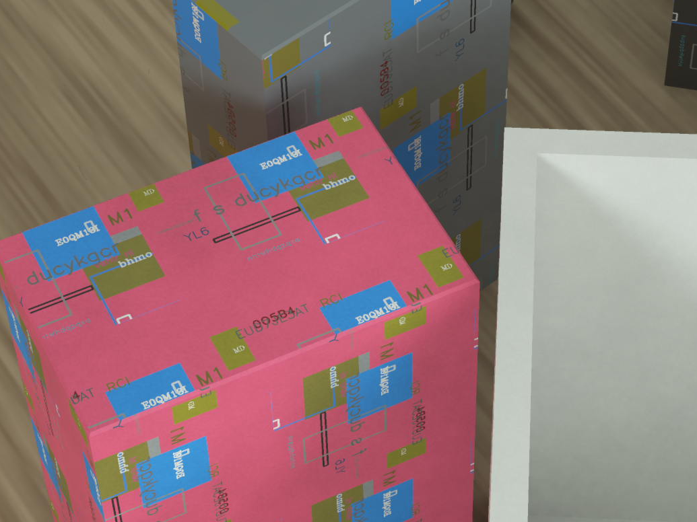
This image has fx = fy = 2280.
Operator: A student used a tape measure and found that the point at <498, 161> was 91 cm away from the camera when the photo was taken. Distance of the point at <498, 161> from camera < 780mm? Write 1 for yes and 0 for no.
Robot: 0
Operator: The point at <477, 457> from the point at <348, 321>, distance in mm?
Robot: 229
